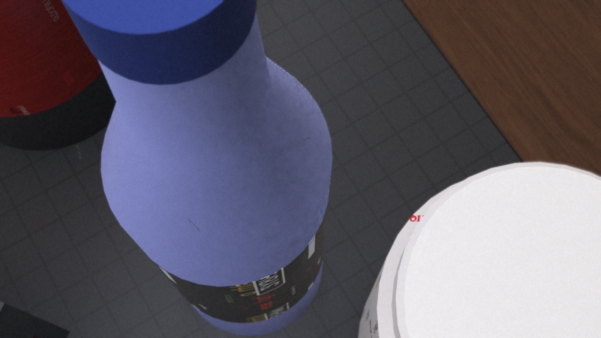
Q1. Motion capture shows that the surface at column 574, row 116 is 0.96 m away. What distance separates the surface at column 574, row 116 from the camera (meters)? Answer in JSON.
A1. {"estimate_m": 0.96}

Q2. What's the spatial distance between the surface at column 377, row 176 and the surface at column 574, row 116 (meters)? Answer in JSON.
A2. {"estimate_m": 0.773}

